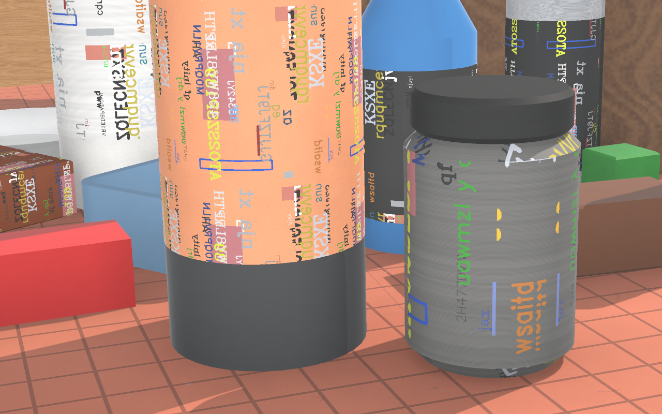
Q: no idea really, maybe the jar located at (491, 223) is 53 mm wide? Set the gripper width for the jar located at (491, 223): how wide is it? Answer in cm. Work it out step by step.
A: Depth ≈ 39.4 cm
Endpoints: (404, 226), (577, 226)
Size in pixels = 577 - 404 = 173 px
Focal length ≈ 1130 px
Real size = depth × size in pixels / focal length = 39.4 × 173 / 1130 = 6.0 cm
